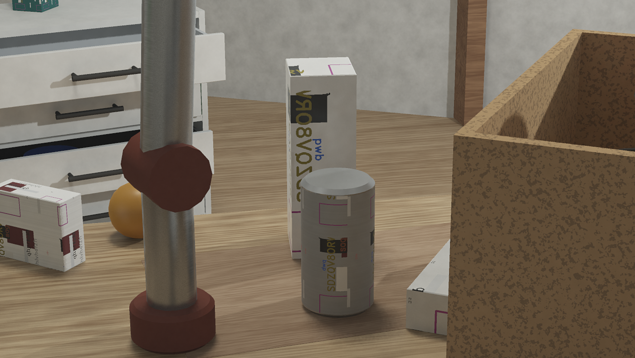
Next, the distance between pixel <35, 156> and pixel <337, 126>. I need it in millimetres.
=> 1423 mm
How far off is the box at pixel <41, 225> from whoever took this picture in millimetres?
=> 1212 mm
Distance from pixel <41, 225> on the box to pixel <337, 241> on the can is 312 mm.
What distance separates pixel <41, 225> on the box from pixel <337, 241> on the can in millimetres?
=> 312 mm
